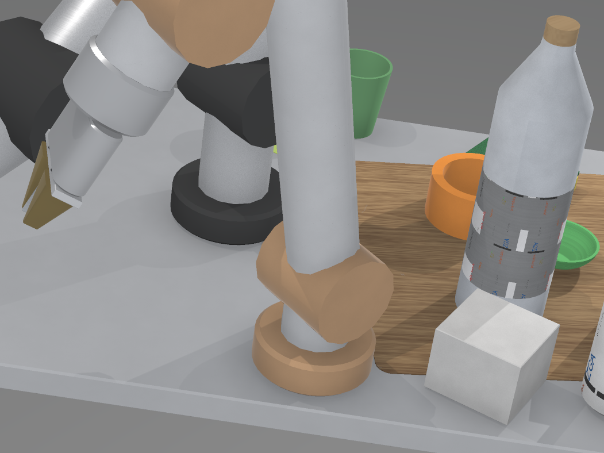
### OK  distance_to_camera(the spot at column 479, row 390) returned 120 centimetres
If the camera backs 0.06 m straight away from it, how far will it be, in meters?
1.26 m

